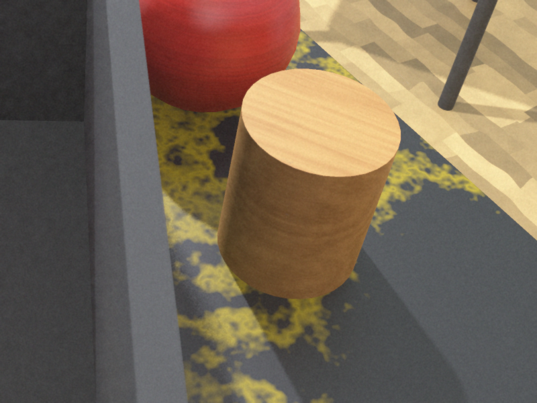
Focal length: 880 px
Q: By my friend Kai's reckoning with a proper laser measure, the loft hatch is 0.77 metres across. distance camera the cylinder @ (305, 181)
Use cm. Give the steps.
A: Actual size ≈ 4.9 cm
Edges: (229, 169), (378, 199)
Size in pixels = sqrt((378 - 229)^2 + (199 - 169)^2) = 152 px
Depth = focal length * actual size / size in pixels = 880 * 4.9 / 152 = 28.4 cm
